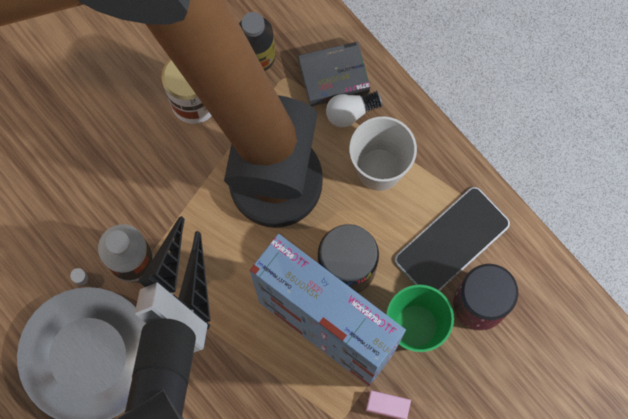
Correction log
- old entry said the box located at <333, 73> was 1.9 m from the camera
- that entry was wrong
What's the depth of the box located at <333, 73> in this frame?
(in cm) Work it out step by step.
Actual span ≈ 8.8 cm
Edge pixels: (303, 81), (364, 66)
Span in pixels = √((364 - 303)² + (81 - 66)²) = 63 px
Focal length ≈ 1320 px
Distance = focal length · actual span / span in pixels = 1320 · 8.8 / 63 = 184.4 cm
